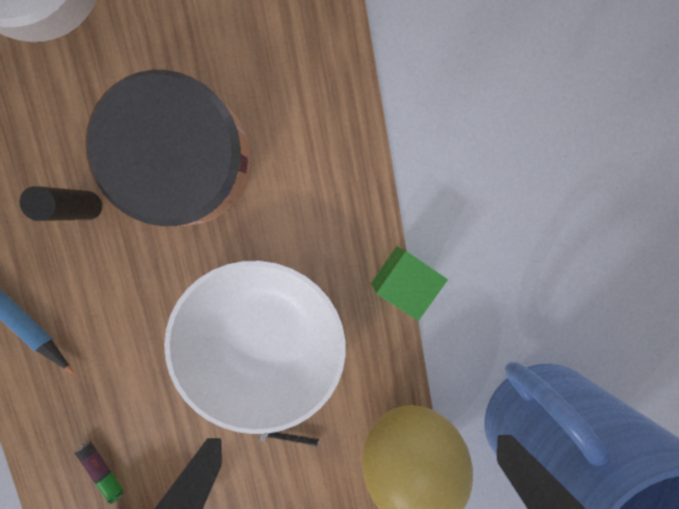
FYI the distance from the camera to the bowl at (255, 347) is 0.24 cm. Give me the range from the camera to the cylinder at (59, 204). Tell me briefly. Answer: It's 0.192m away.
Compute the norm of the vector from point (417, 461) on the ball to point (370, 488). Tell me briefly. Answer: roughly 0.036m
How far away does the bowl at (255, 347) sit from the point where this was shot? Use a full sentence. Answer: I think there's been a mix-up: it looks like 0.237m, not 0.24 cm.
